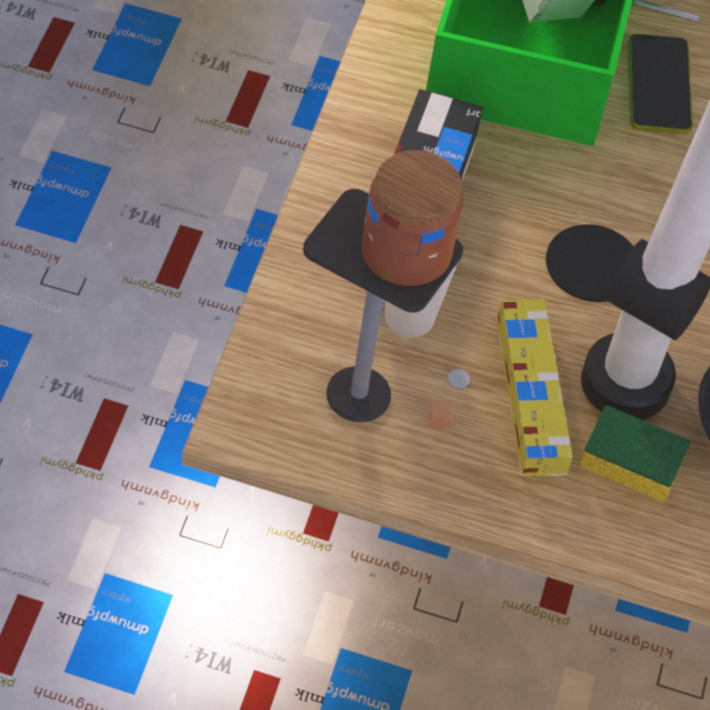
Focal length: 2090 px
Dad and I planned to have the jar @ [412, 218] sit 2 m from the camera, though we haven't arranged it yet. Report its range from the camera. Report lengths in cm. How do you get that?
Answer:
True span ≈ 8.2 cm
Endpoints: (367, 211), (458, 225)
Span in pixels = sqrt((458 - 367)^2 + (225 - 211)^2) = 92 px
Depth = focal length * true span / span in pixels = 2090 * 8.2 / 92 = 186.3 cm
